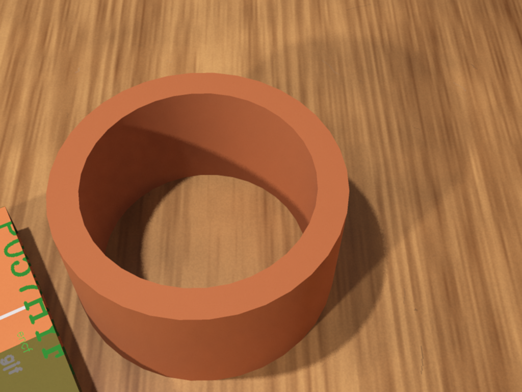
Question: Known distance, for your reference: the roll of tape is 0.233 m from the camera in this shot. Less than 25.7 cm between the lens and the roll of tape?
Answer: yep

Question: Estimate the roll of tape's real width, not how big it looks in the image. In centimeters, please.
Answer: 8.1

